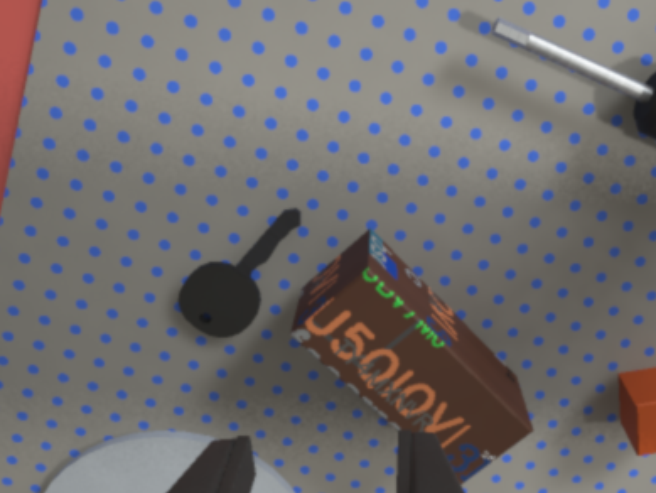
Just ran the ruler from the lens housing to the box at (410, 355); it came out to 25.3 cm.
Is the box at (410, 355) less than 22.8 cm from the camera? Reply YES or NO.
NO
